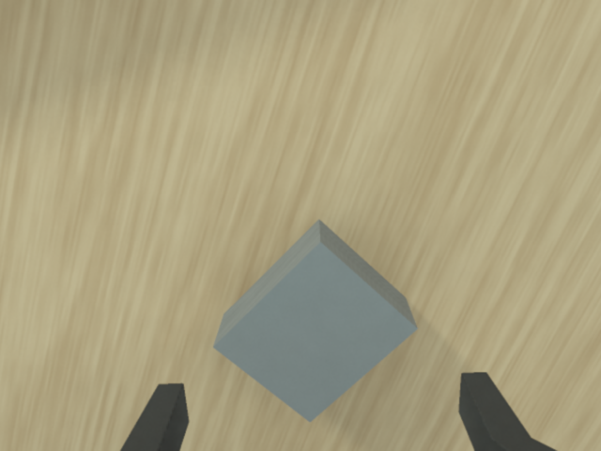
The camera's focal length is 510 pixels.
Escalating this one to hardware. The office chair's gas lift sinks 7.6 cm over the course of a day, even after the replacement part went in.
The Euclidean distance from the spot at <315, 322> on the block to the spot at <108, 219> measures 7.4 cm.
